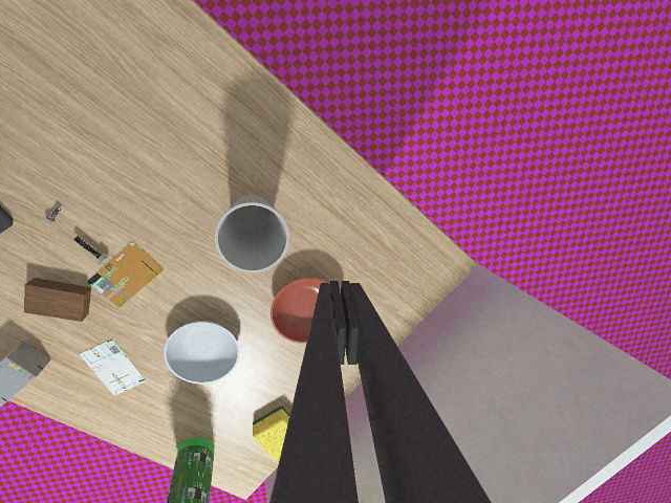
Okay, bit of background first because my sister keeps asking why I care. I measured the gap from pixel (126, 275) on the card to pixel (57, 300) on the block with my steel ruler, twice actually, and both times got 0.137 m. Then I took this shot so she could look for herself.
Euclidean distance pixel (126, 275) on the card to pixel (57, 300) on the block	0.137 m
